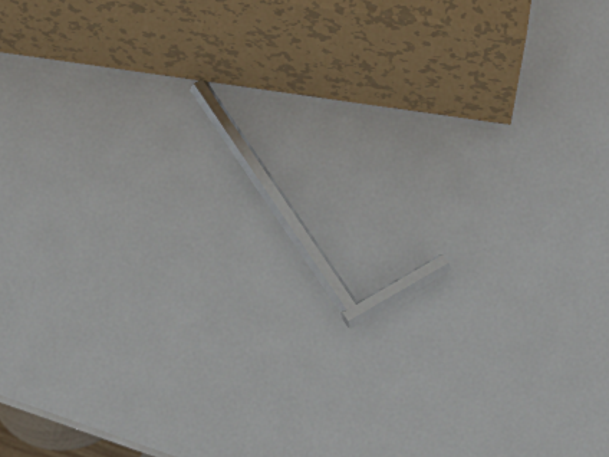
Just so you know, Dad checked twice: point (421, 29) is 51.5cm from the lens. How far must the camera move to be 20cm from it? 31.5cm
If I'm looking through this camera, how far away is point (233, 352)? 52.7cm
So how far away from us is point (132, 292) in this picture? 53.6cm
